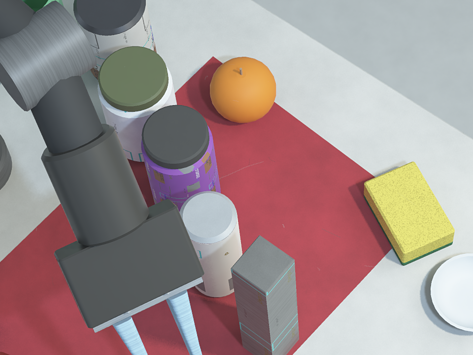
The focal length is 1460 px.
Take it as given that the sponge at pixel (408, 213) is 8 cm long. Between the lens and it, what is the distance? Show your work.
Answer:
Actual size = 8.0 cm, as given
Endpoints: (386, 172), (431, 253)
Size in the image = √((431 − 386)² + (253 − 172)²) = 93 px
Depth = focal length × actual size ÷ size in the image = 1460 × 8.0 ÷ 93 = 125.6 cm
